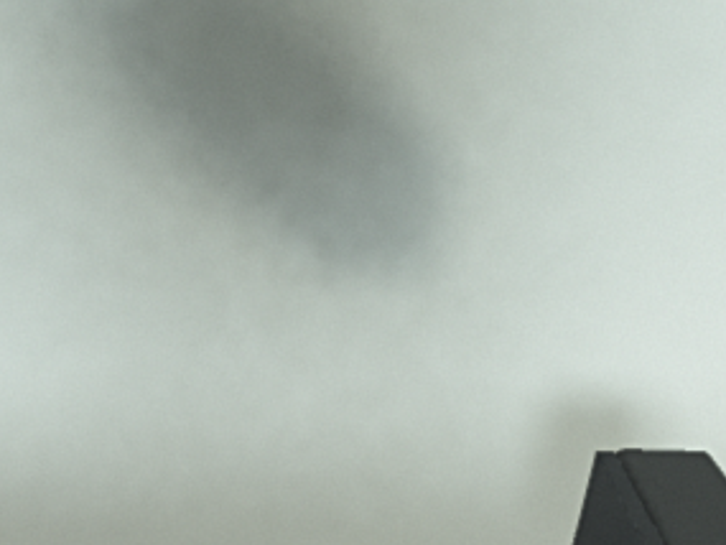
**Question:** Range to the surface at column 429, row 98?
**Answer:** 15 cm

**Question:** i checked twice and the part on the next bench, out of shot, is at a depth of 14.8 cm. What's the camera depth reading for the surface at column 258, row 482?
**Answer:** 16.8 cm

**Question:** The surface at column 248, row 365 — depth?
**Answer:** 16 cm

